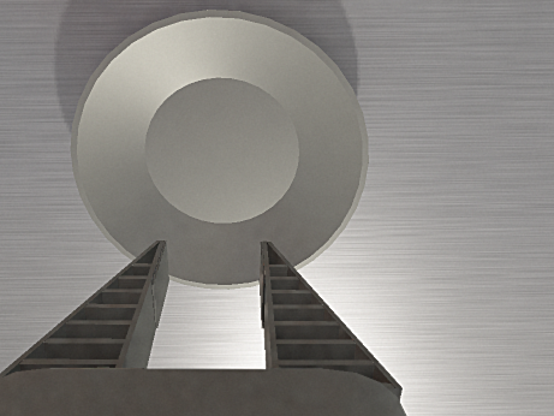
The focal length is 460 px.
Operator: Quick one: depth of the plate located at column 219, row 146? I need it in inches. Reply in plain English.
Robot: Close to 9.3 inches.
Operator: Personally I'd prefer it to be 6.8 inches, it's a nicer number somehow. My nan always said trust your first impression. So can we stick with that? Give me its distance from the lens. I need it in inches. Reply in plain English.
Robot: Roughly 9.3 inches from the viewpoint.
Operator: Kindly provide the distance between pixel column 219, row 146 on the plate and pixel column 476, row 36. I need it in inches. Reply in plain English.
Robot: Roughly 5.4 inches in a straight line.
